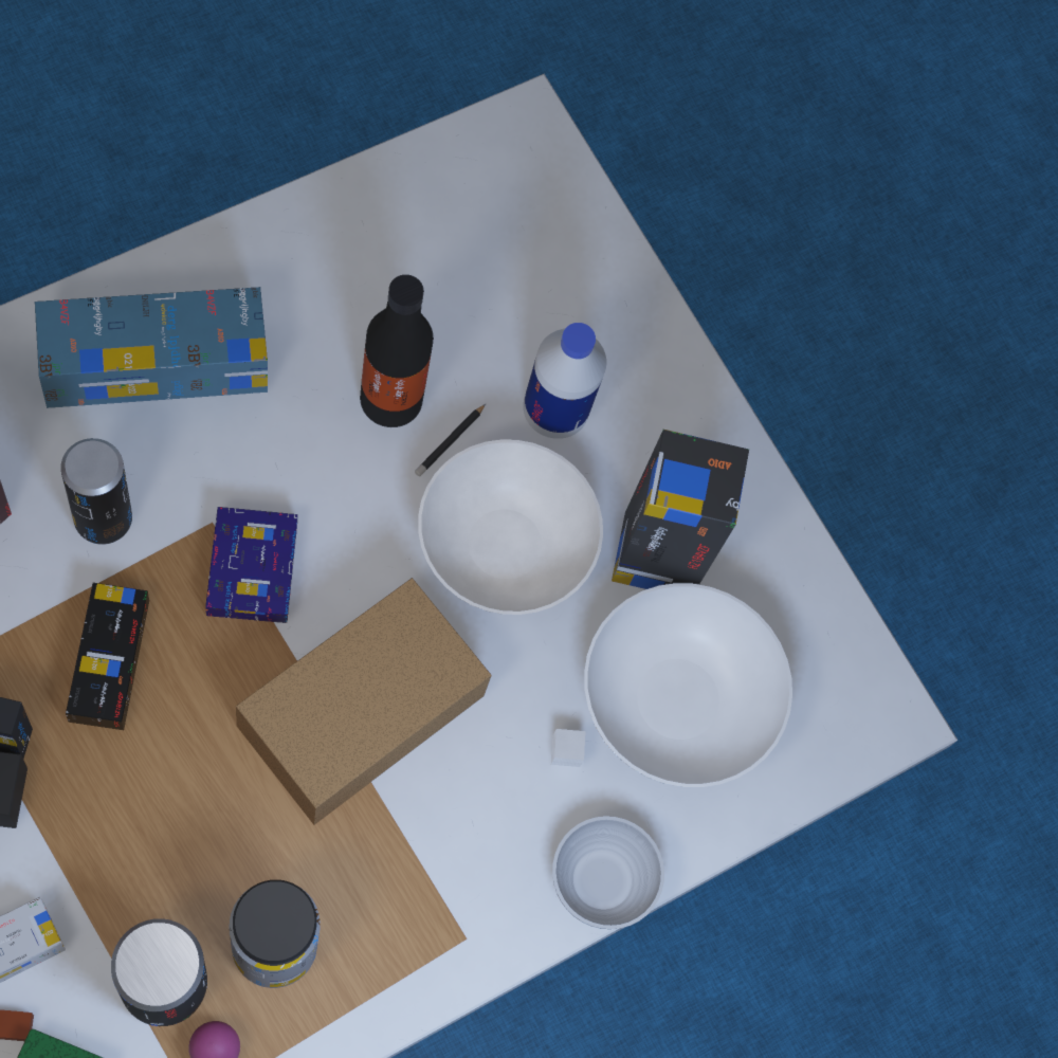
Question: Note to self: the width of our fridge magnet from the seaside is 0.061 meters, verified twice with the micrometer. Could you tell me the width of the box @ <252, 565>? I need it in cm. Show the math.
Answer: Distance ≈ 189.0 cm
Endpoints: (211, 560), (292, 569)
Span in the image = sqrt((292 - 211)^2 + (569 - 560)^2) = 81 px
Focal length ≈ 2090 px
True span = distance * span in the image / focal length = 189.0 * 81 / 2090 = 7.3 cm
